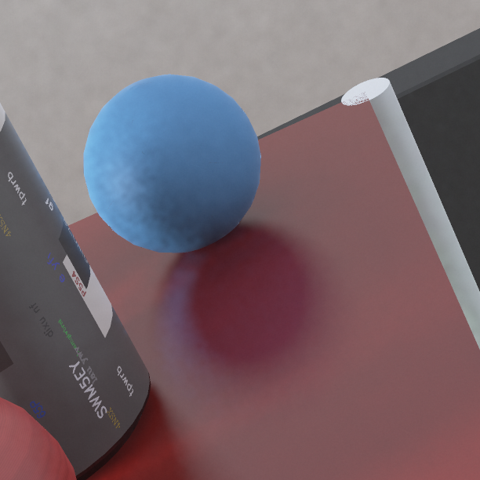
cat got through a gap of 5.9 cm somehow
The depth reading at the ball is 49.7 cm.
